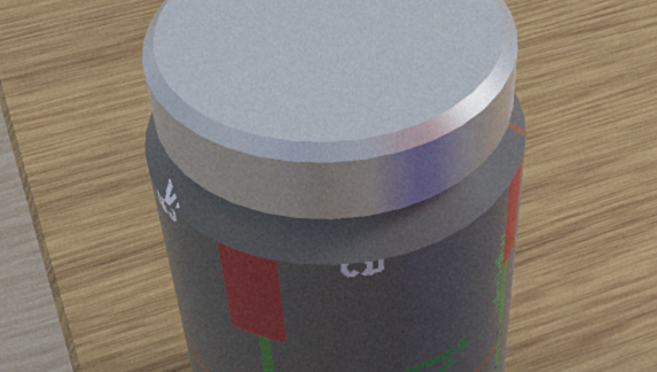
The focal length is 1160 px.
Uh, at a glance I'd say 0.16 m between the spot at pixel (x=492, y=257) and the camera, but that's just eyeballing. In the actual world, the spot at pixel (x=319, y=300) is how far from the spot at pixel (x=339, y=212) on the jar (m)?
0.017 m
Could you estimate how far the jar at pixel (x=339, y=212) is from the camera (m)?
0.166 m
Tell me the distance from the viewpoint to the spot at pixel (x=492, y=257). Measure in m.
0.187 m
